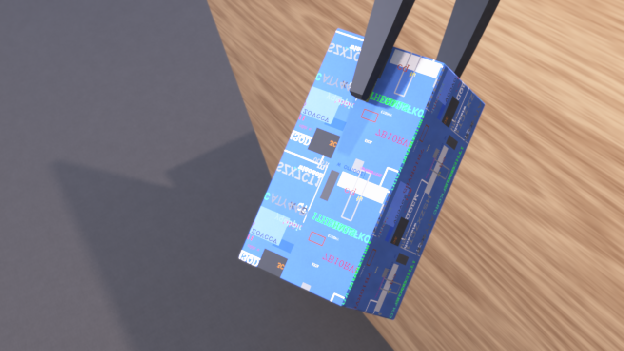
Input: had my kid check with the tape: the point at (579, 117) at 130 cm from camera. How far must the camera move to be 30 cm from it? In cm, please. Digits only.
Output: 100
